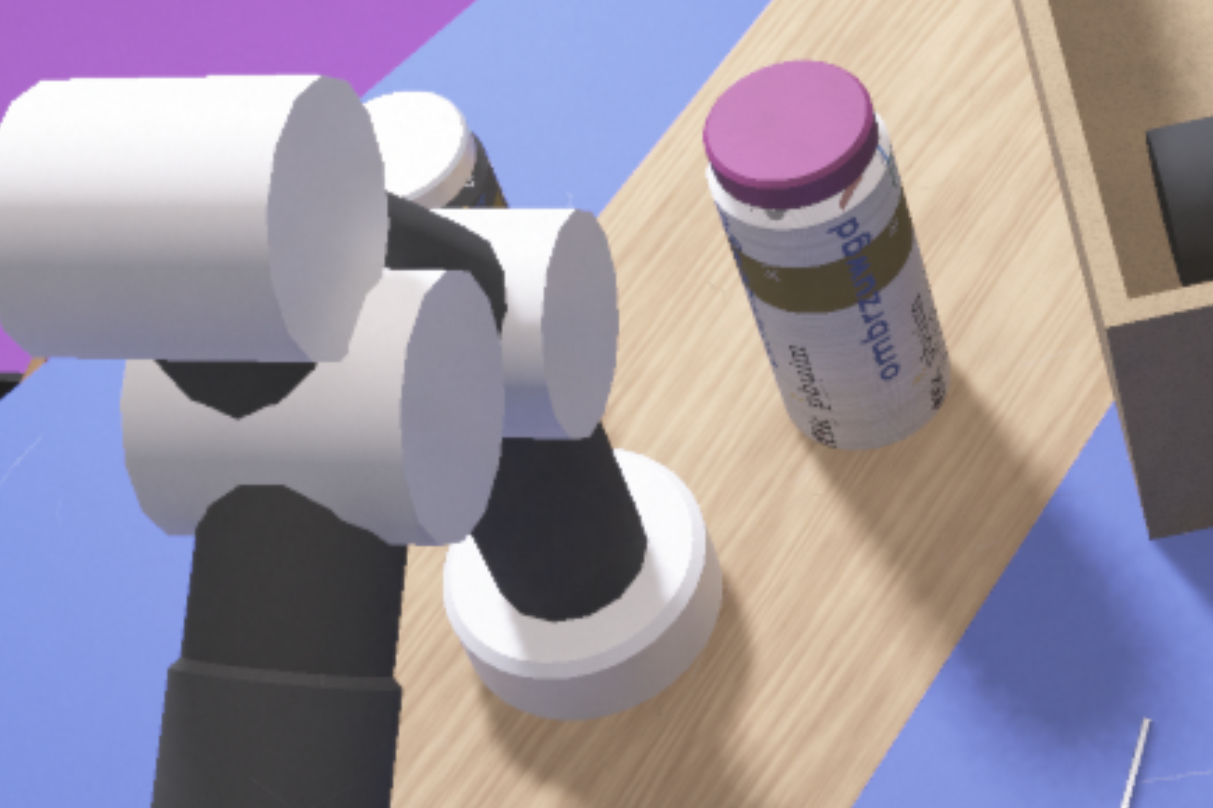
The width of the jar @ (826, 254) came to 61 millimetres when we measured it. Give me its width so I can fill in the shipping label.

The span of the jar @ (826, 254) from edge to edge is 61 millimetres.

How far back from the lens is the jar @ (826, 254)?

Measured from the camera, the jar @ (826, 254) is 946 millimetres away.

